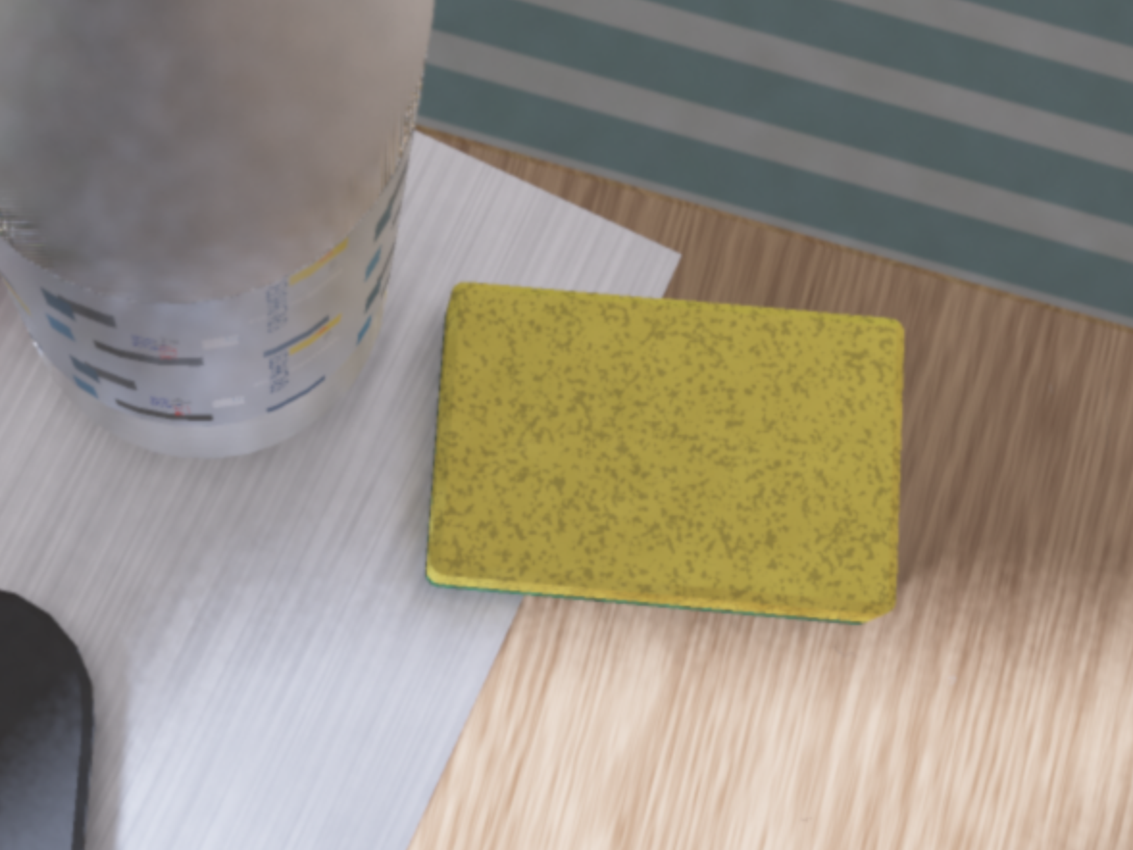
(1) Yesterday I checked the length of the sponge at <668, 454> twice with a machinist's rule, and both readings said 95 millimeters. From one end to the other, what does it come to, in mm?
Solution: 95 millimeters
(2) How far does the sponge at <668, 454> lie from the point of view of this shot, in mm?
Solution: 531 millimeters
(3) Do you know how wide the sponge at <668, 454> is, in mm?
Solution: 63 millimeters
